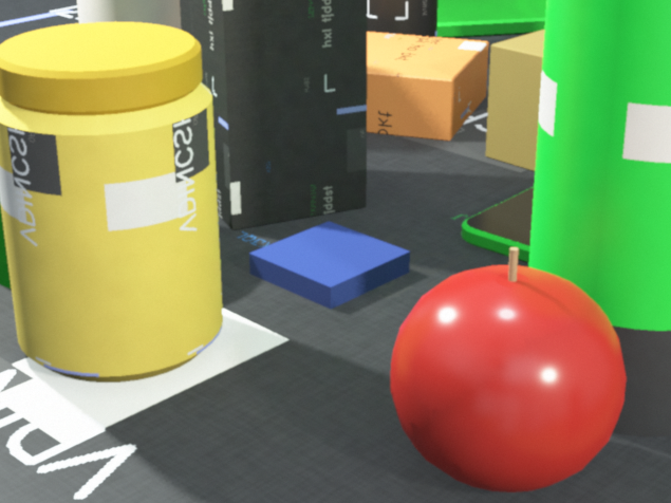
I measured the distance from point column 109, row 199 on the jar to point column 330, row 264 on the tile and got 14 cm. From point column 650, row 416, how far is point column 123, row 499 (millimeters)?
188 mm
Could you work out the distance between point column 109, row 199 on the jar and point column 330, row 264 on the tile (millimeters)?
140 mm
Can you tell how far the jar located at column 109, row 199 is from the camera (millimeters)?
437 mm
